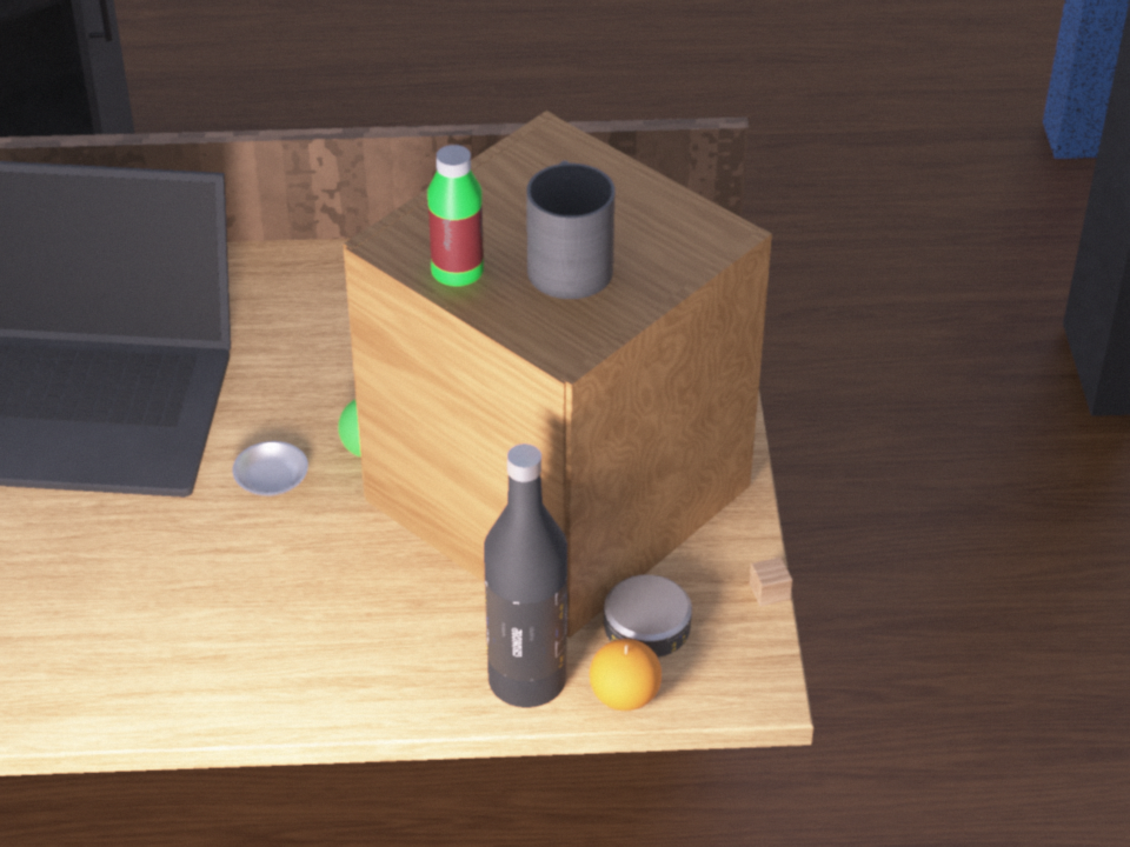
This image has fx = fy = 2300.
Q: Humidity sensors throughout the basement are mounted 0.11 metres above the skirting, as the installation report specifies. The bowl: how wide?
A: approx. 0.08 metres
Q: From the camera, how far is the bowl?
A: approx. 2.41 metres
